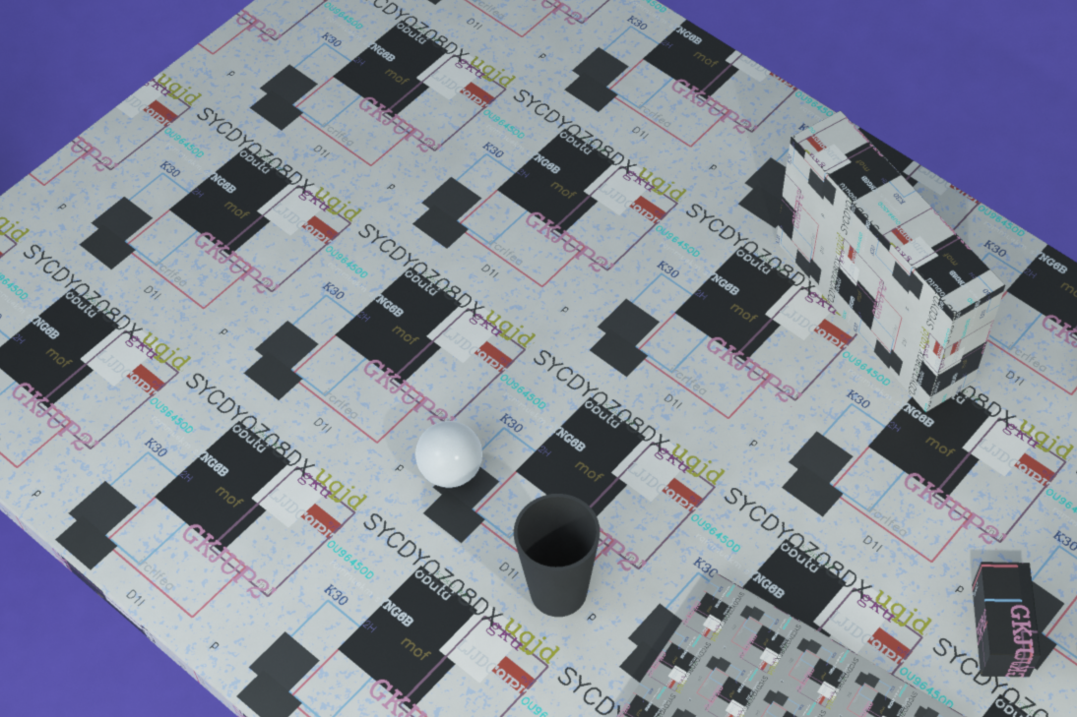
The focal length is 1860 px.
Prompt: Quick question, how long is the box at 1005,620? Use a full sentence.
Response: The longest visible dimension of the box at 1005,620 is 0.09 m.

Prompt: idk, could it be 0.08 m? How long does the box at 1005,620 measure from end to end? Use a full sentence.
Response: The true length of the box at 1005,620, not its pixel size, is 0.09 m.

